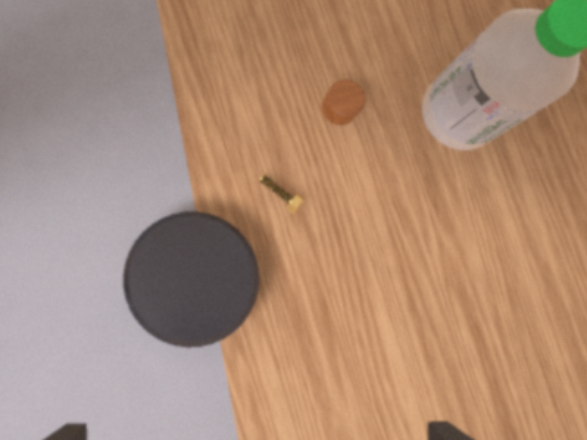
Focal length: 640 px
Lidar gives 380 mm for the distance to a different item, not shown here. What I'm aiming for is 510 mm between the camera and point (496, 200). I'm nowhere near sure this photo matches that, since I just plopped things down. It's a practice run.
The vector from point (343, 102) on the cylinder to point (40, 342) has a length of 257 mm.
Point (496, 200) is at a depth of 472 mm.
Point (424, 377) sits 441 mm from the camera.
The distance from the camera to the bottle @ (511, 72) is 370 mm.
